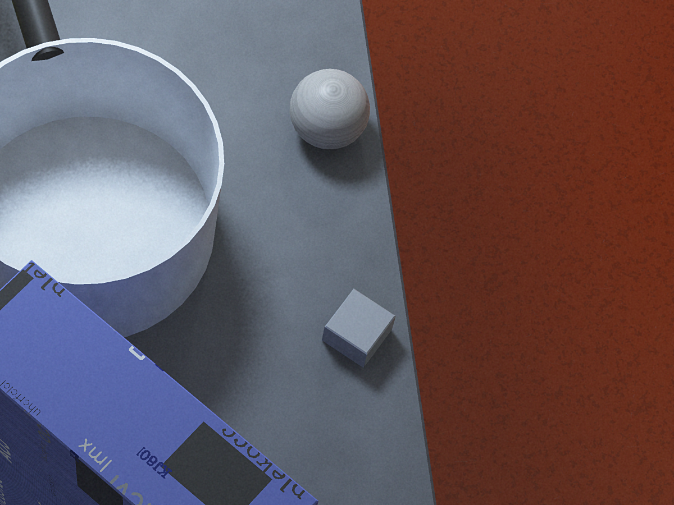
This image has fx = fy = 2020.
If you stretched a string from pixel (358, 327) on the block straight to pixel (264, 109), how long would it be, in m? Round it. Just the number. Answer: 0.2
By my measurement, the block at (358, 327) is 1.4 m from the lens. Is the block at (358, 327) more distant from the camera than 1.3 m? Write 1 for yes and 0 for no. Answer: 1
